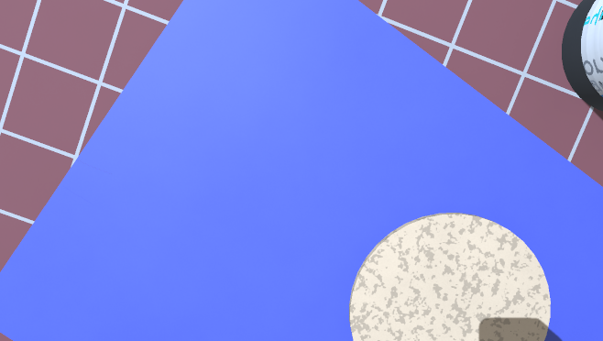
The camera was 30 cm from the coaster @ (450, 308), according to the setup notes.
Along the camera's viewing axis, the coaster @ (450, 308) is 30 cm out.
